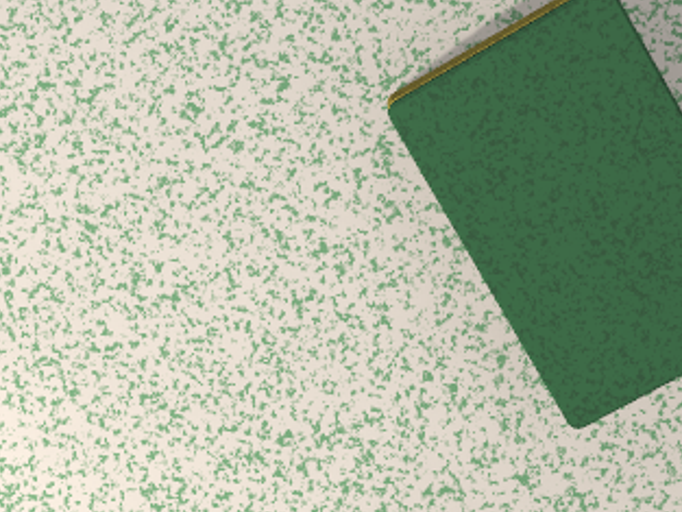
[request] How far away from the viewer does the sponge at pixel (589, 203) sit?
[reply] 294 mm.
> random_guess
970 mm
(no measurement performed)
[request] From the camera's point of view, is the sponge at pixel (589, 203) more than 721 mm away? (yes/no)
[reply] No.
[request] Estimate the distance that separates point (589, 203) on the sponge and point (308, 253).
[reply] 76 mm.
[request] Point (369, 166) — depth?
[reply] 321 mm.
